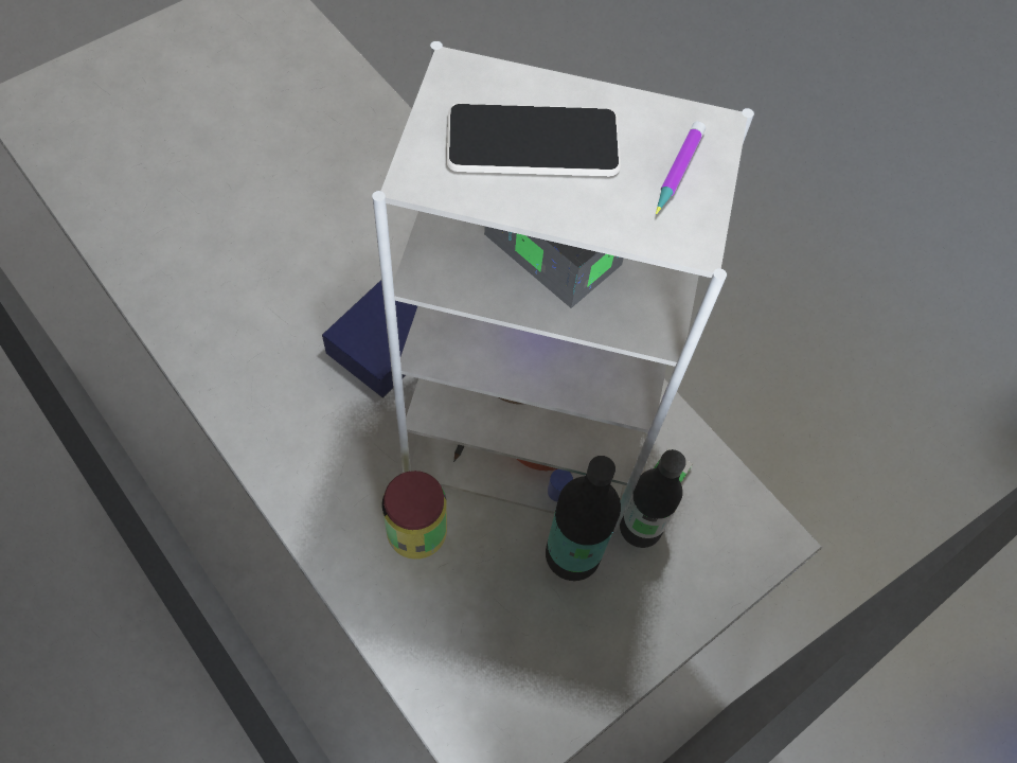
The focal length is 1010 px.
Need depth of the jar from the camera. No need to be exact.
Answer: 1.26 meters.
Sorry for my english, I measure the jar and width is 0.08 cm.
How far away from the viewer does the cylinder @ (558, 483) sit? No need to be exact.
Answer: 1.37 meters.
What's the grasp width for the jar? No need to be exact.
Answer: It looks closer to 0.08 meters, so I'd double-check that 0.08 cm.
